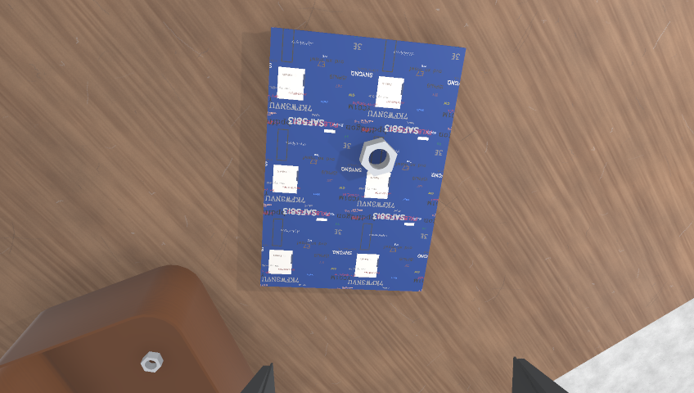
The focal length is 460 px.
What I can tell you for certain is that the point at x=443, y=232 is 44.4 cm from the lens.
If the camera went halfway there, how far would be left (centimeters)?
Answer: 22.2 cm
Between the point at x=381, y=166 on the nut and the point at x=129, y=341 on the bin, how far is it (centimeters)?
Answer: ~29.7 cm
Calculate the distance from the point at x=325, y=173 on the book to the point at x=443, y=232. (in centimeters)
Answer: ~13.2 cm
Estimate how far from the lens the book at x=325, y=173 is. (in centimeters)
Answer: ~39.5 cm
